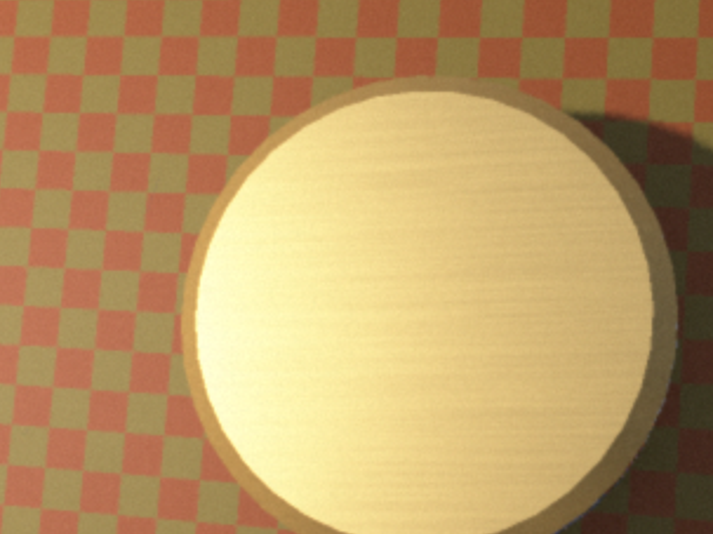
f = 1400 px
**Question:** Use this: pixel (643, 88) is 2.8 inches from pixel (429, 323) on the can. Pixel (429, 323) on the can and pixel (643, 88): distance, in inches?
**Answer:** 2.8 inches

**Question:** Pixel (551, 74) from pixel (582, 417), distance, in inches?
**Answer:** Approximately 3.1 inches

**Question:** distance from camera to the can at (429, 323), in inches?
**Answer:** Approximately 9.4 inches

